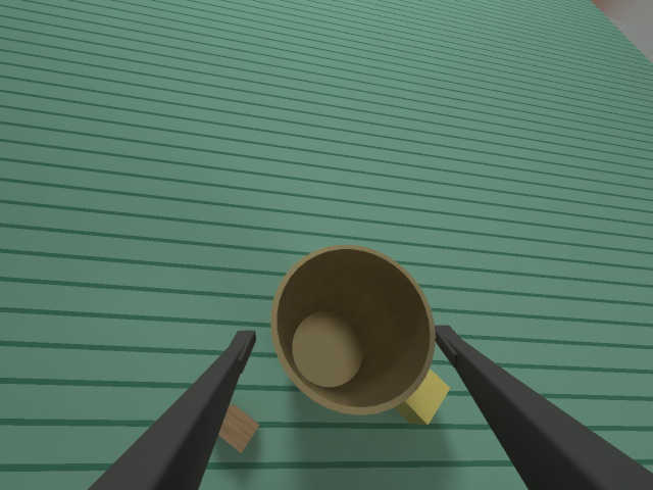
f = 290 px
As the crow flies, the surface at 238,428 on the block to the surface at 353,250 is 13 cm.
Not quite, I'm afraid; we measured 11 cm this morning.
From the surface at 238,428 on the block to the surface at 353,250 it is 11 cm.
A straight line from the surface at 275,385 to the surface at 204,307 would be 7 cm long.
